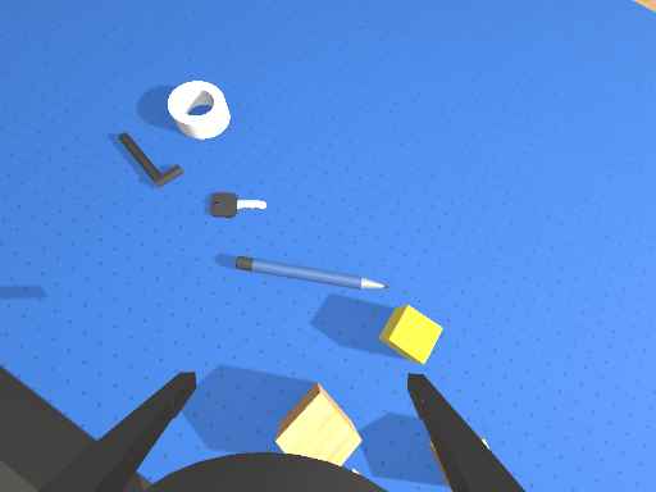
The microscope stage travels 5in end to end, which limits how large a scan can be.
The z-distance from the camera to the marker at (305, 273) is 9in.
